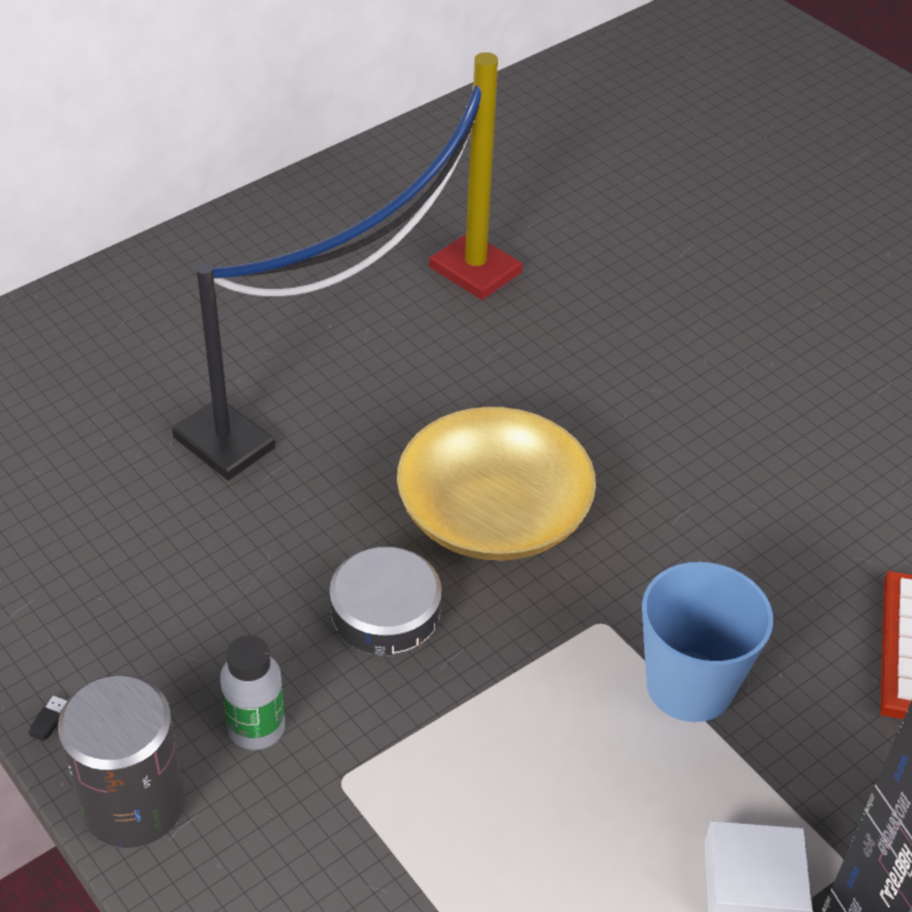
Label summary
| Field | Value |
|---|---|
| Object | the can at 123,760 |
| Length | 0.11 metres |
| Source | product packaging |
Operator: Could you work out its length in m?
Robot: 0.11
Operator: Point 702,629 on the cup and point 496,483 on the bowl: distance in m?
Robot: 0.2
